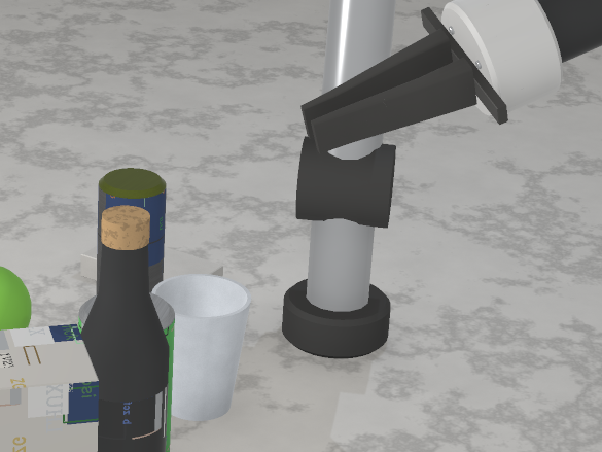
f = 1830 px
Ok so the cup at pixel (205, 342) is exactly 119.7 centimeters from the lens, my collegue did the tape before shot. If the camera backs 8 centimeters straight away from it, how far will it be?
127.7 centimeters
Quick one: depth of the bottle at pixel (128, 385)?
103.9 centimeters
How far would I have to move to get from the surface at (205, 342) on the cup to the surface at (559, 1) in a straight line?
37.8 centimeters
